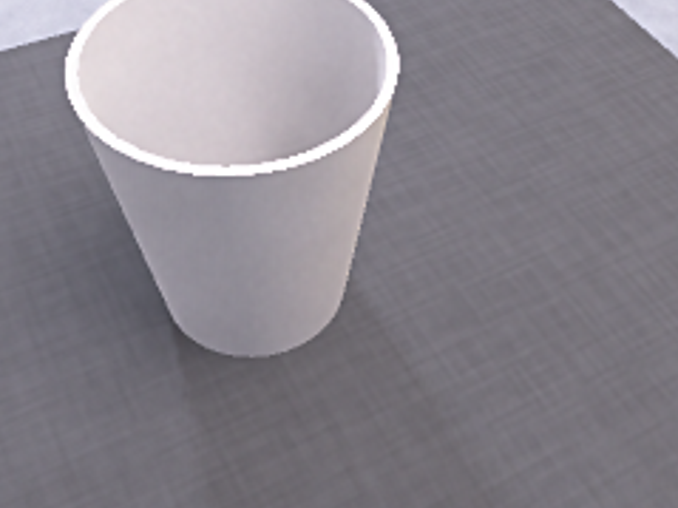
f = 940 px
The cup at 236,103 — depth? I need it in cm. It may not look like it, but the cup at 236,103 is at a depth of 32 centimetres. 32 centimetres.
